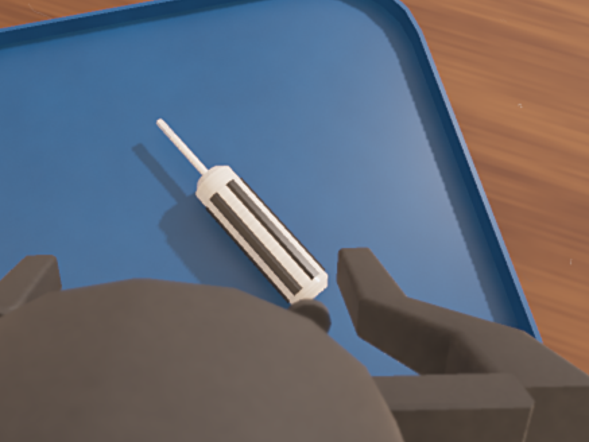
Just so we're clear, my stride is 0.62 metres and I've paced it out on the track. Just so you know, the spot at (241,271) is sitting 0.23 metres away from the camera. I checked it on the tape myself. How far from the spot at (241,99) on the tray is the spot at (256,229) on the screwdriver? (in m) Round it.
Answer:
0.08 metres
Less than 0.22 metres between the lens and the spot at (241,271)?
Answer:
Nope
